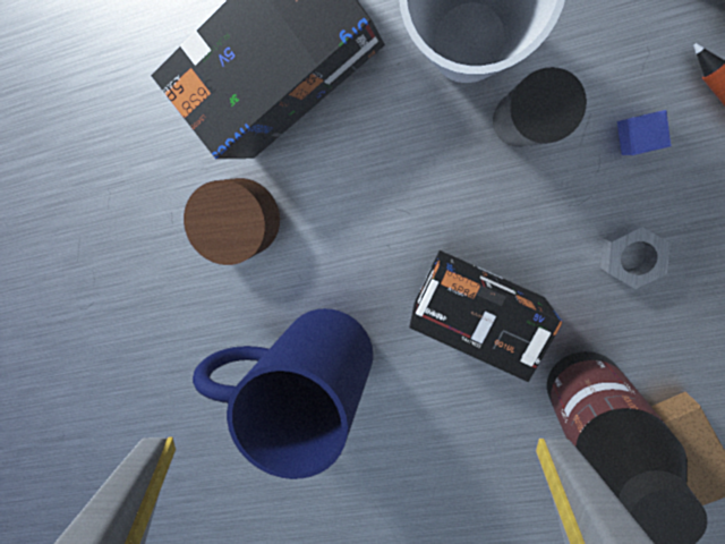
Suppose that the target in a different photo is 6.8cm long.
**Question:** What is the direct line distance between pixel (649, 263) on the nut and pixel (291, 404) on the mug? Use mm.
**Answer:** I get 239 millimetres.

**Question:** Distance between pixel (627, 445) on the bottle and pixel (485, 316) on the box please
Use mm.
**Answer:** My estimate is 91 millimetres.

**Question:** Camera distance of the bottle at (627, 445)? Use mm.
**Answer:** About 235 millimetres.

